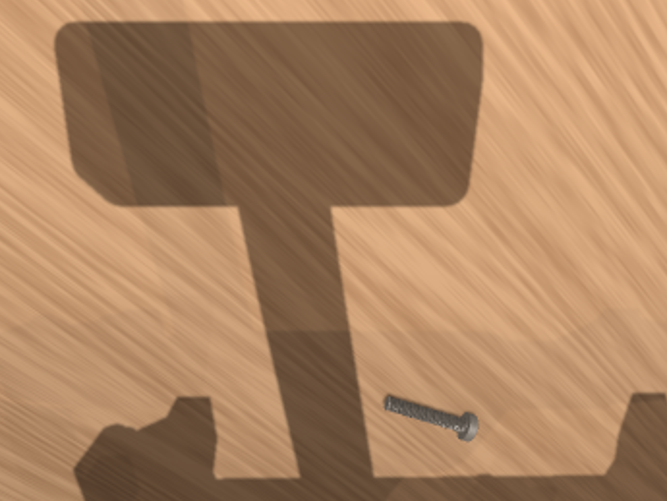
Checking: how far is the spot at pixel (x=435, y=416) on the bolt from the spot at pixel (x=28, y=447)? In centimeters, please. Around 11.7 centimetres.
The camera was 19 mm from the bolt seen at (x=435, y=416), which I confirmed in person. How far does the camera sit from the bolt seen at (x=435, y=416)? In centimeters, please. I think there's been a mix-up: it looks like 18.9 centimetres, not 19 mm.
